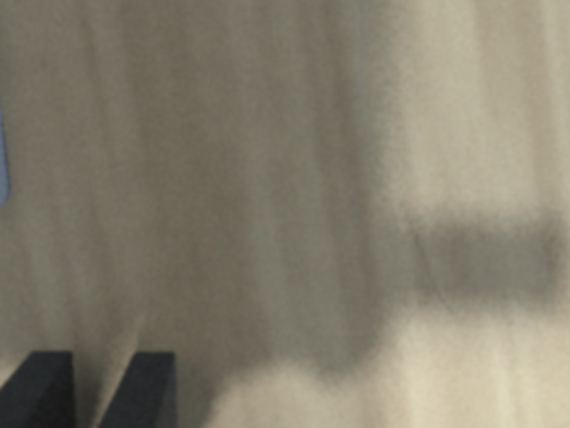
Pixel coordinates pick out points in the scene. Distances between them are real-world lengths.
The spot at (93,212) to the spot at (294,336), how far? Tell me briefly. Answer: approx 3.2cm
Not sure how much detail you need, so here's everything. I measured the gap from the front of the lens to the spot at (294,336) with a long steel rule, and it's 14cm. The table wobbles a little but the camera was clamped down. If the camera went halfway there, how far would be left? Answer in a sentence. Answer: Going by the figure you gave, it's 7cm.
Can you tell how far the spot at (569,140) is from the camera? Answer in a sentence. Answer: The camera is 13.3cm from the spot at (569,140).
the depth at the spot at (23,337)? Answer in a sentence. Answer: The camera is 14.2cm from the spot at (23,337).
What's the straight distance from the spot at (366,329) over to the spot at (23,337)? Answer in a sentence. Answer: I get 4.6cm.
